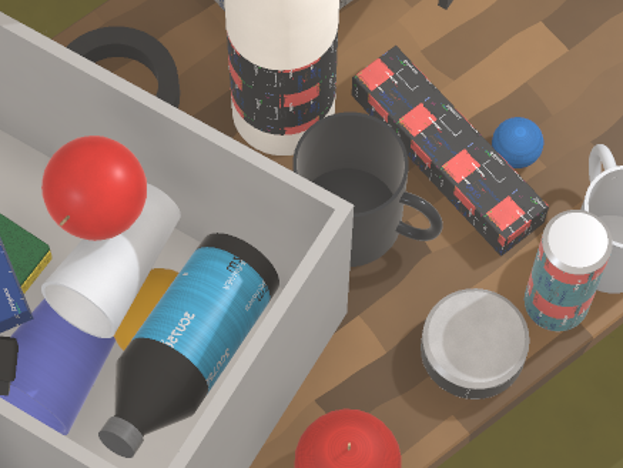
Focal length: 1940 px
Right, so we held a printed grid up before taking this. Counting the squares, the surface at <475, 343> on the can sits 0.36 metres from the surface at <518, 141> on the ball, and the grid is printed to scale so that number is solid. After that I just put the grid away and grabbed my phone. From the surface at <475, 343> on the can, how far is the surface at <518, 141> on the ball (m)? That's given as 0.36 metres.
